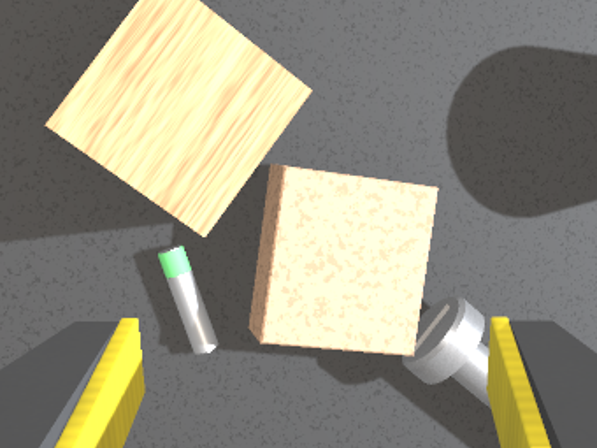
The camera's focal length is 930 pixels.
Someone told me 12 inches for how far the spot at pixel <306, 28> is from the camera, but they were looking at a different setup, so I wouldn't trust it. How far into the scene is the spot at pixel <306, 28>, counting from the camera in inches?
About 15.3 inches from the camera.
